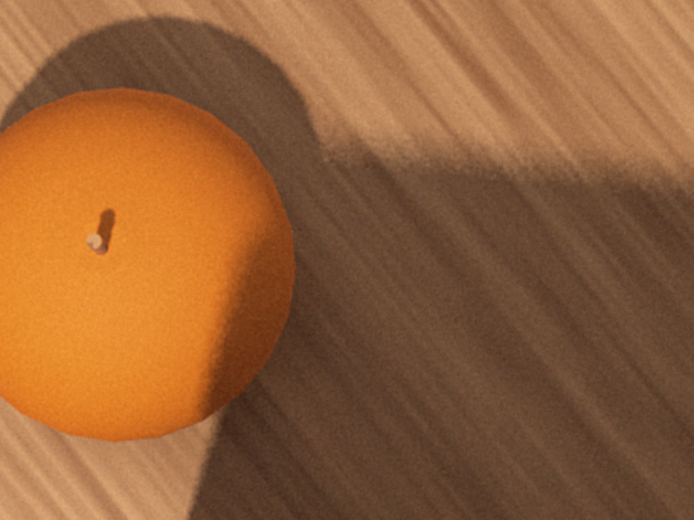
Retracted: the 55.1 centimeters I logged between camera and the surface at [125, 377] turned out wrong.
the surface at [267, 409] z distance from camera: 55 centimeters.
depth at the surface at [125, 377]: 50.1 centimeters.
